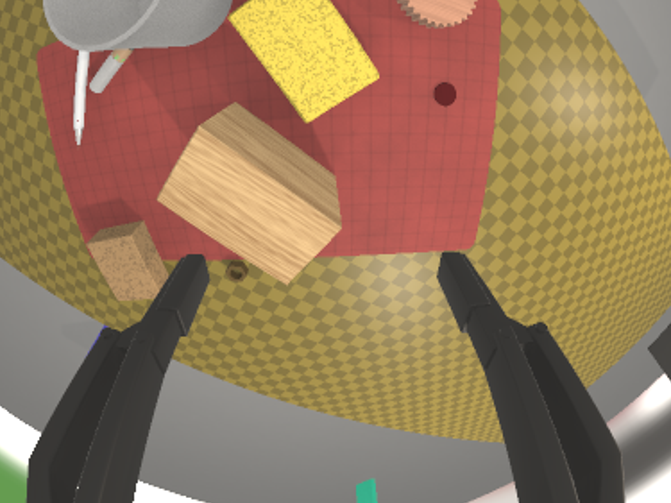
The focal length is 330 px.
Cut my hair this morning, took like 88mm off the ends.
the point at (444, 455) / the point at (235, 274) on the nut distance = 2713mm
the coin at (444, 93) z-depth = 236mm
